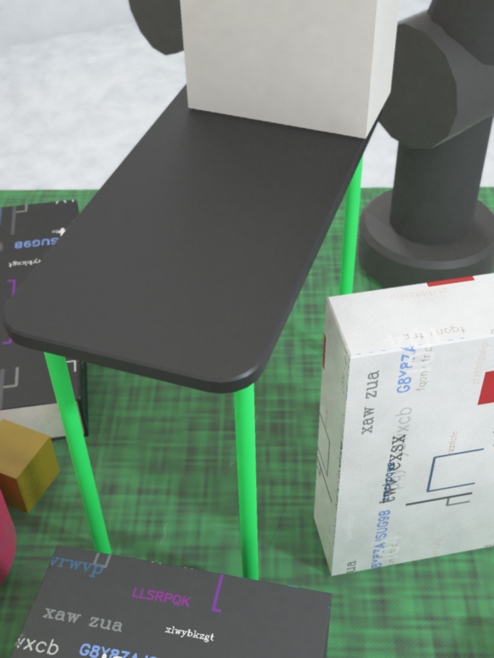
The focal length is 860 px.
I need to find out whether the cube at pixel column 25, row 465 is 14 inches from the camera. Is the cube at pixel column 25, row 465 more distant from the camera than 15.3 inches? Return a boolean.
true
